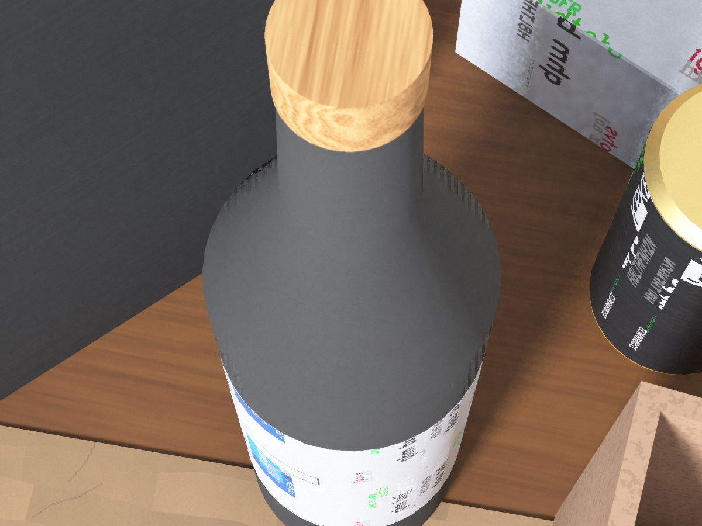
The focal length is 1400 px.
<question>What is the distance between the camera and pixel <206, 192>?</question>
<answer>50 centimeters, roughly.</answer>
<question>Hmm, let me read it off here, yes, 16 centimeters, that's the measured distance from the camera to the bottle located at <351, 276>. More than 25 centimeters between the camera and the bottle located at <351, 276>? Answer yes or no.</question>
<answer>no</answer>
